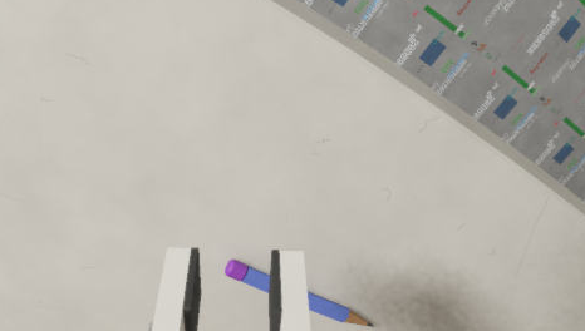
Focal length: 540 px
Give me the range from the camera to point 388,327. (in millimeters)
302
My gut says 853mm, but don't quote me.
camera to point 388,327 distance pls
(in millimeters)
302
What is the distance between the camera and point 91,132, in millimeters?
226
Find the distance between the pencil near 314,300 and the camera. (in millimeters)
277
